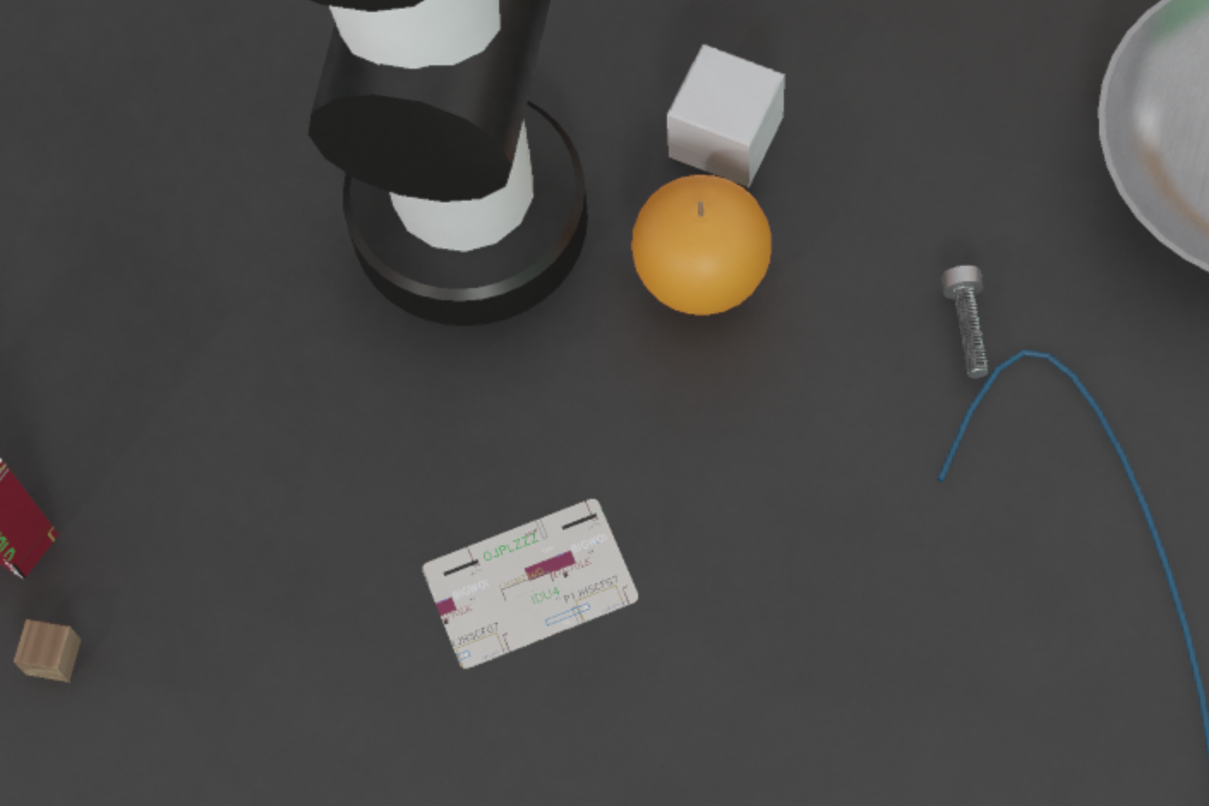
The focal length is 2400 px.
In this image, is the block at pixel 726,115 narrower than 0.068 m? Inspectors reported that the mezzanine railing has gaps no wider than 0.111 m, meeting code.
yes
